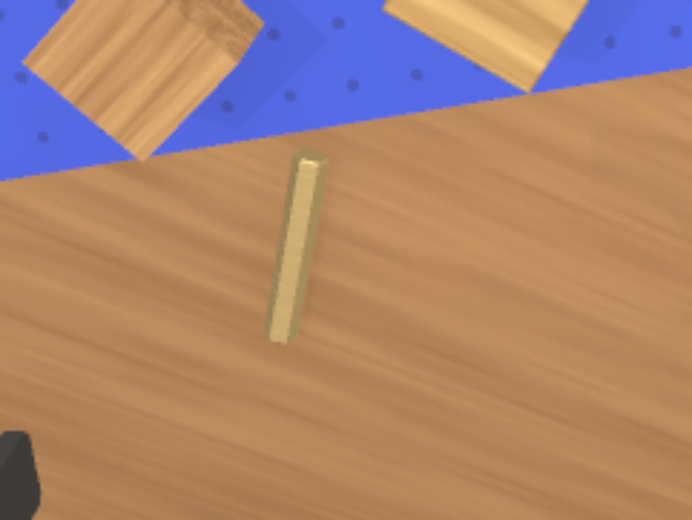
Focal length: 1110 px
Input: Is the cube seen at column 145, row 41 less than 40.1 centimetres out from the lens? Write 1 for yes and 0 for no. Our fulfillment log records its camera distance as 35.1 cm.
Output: 1
